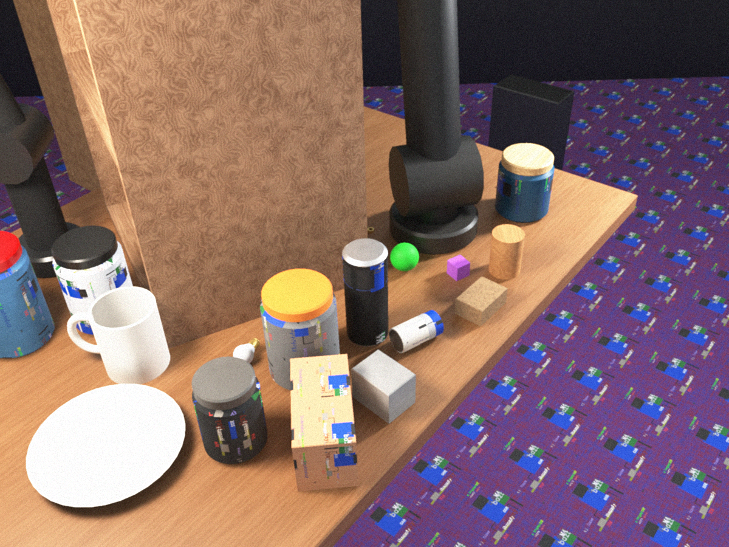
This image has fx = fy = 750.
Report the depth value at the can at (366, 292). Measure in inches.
It's 34 in away.
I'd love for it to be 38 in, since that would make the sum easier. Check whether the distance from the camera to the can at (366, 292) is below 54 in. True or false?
True.
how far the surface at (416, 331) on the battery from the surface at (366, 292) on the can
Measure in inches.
Around 3 in, point to point.
